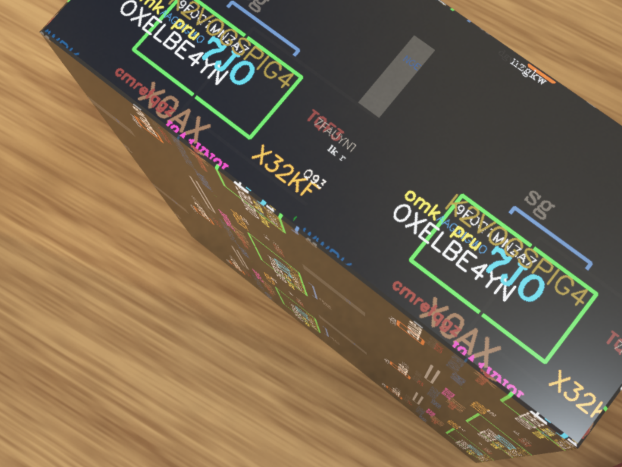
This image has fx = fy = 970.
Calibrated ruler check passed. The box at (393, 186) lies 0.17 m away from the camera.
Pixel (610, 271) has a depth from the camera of 0.164 m.
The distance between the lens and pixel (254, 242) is 0.227 m.
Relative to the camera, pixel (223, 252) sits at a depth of 0.305 m.
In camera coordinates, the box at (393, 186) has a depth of 0.17 m.
